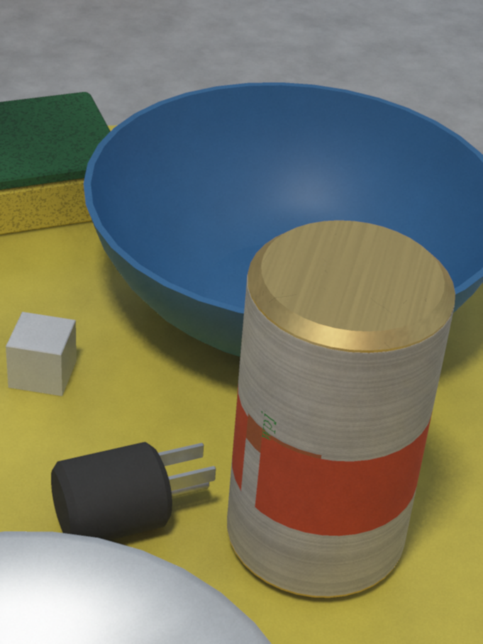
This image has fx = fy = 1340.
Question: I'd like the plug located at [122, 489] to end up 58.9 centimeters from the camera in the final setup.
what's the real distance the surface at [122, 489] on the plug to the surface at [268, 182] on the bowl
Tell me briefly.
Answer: Just about 22.2 centimeters.

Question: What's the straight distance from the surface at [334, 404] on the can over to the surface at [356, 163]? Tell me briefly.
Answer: Approximately 25.3 centimeters.

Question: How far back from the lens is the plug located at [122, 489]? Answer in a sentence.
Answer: The camera is 47.3 centimeters from the plug located at [122, 489].

